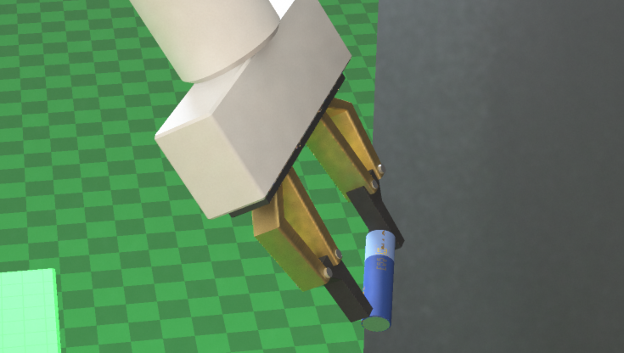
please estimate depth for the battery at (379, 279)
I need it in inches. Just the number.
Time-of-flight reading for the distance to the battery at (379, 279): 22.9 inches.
22.9
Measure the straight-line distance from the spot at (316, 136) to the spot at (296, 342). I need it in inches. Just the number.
47.1
